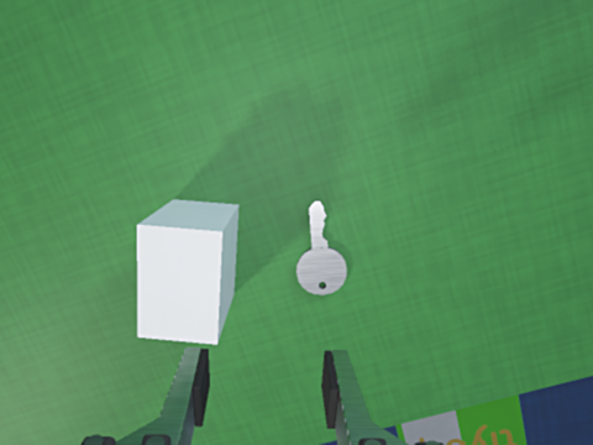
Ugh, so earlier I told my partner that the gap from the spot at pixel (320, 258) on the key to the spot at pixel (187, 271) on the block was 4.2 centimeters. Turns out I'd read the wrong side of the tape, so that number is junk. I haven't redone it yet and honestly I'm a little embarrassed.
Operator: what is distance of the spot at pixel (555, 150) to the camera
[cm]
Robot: 20.9
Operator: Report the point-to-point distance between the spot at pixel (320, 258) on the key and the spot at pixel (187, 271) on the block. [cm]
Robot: 7.5
